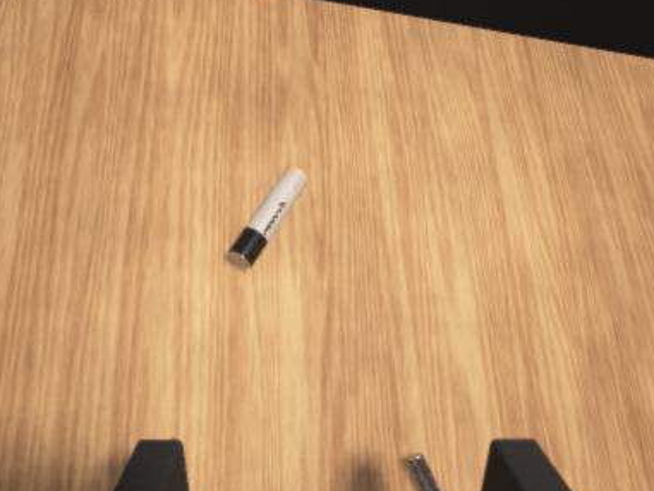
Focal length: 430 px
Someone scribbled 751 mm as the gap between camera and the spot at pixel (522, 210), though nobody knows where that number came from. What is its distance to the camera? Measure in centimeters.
Around 21.3 centimetres.
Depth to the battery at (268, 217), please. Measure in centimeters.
Around 16.3 centimetres.
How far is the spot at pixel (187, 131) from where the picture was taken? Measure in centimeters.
Around 17.9 centimetres.
